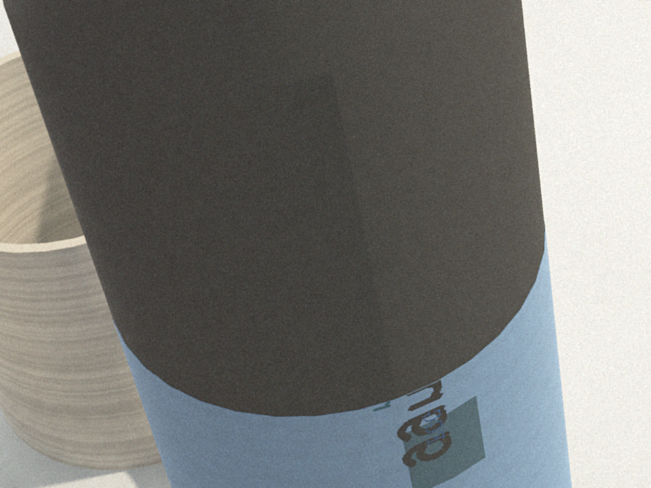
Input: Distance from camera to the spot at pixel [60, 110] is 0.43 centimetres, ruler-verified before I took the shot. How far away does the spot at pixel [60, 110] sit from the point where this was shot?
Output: That 0.43 centimetres doesn't fit this picture. I'd estimate 30 centimetres.
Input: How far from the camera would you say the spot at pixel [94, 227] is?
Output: I'd estimate 32.2 centimetres.
